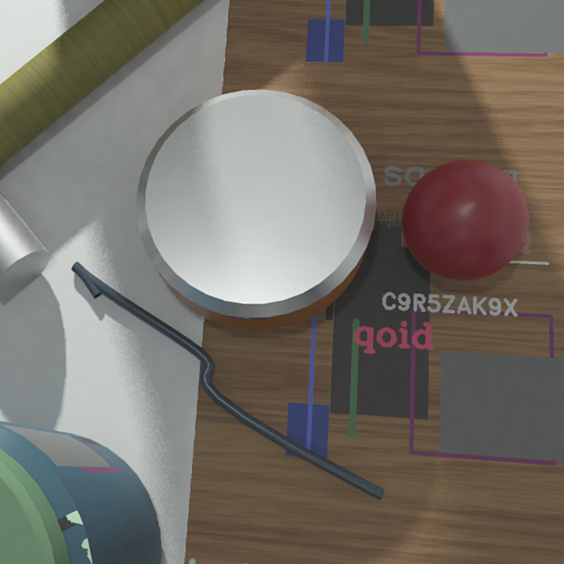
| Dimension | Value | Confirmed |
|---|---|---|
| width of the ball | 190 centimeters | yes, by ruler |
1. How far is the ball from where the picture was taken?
Approximately 27 centimeters.
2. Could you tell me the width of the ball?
That 190 centimeters doesn't fit this picture. I'd estimate 4 centimeters.
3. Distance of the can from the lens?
Approximately 28 centimeters.
